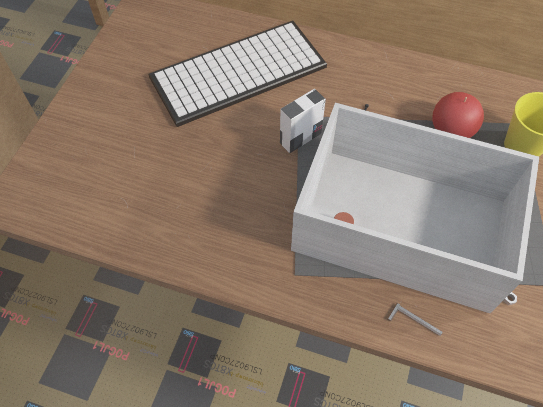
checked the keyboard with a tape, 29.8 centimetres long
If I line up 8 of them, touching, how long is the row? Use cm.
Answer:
238.4
